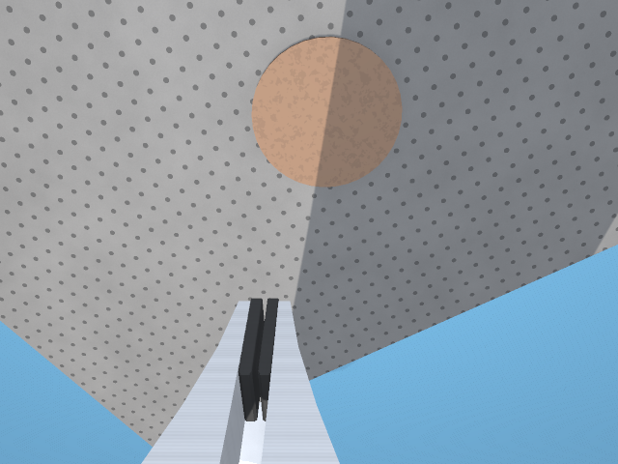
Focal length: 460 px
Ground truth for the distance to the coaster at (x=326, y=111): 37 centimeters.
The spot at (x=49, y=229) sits 42.3 centimeters from the camera.
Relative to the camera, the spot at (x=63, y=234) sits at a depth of 42.5 centimeters.
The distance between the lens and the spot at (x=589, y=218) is 42.8 centimeters.
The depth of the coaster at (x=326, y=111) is 37 centimeters.
